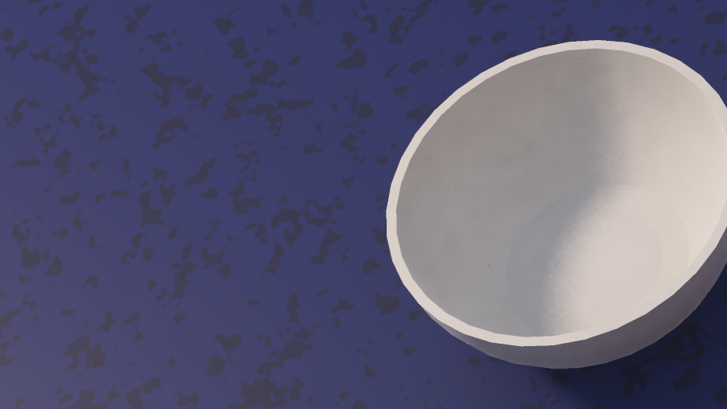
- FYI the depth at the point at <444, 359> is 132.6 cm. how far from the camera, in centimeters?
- 132.6 cm.
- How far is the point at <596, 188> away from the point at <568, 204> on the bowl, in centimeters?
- 1.3 cm.
